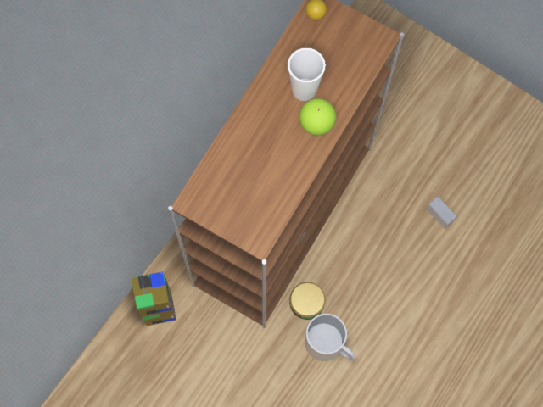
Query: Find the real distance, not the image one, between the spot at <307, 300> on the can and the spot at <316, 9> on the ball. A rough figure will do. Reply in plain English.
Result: Measured in 3D, the distance from the spot at <307, 300> on the can to the spot at <316, 9> on the ball is 0.8 meters.
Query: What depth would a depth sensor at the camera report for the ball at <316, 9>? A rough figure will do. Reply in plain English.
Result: The ball at <316, 9> is at a depth of 1.9 meters.
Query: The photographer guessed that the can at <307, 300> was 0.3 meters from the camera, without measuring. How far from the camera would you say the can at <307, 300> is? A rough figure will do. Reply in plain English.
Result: The range from the camera to the can at <307, 300> is 2.4 meters.
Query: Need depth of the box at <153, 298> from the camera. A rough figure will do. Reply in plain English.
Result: Relative to the camera, the box at <153, 298> sits at a depth of 2.2 meters.
